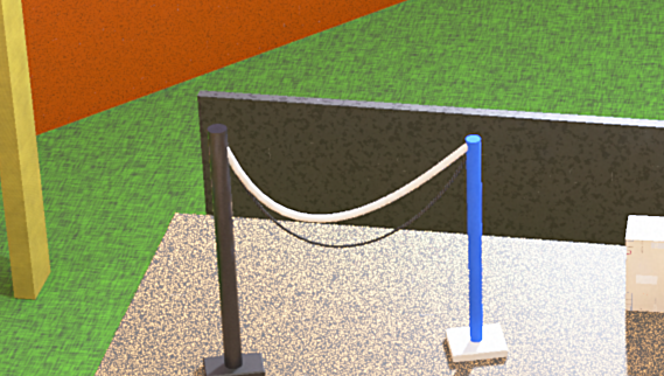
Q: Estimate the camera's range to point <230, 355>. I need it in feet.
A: 13.4
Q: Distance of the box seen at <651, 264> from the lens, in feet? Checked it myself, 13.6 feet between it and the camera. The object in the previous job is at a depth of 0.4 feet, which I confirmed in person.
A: 13.6
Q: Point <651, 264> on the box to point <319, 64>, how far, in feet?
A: 8.9
